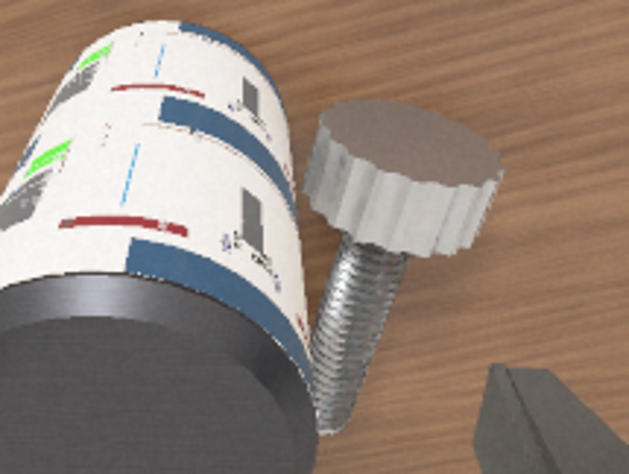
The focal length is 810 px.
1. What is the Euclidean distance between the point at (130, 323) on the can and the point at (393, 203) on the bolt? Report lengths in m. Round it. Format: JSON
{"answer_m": 0.1}
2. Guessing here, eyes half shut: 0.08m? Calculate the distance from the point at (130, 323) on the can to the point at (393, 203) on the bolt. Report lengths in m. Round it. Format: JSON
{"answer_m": 0.1}
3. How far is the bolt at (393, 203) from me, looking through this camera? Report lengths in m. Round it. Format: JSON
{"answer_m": 0.19}
